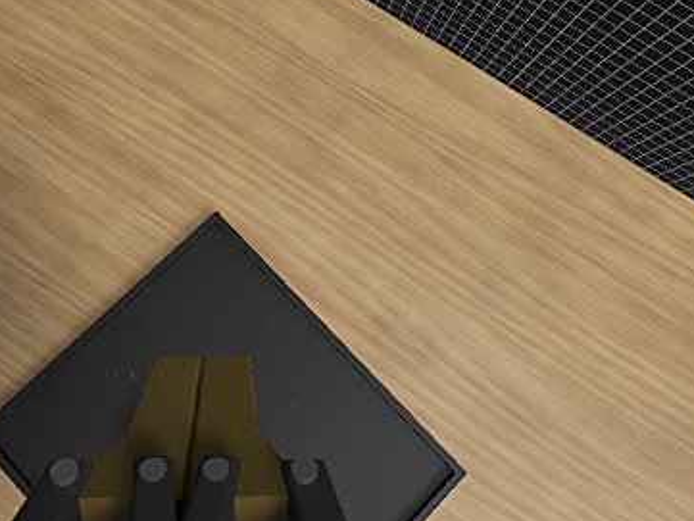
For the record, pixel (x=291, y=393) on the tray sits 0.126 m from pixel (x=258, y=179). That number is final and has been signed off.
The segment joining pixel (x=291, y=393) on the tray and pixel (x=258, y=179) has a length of 0.126 m.
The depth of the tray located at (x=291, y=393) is 0.404 m.
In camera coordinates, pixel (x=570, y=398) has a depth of 0.431 m.
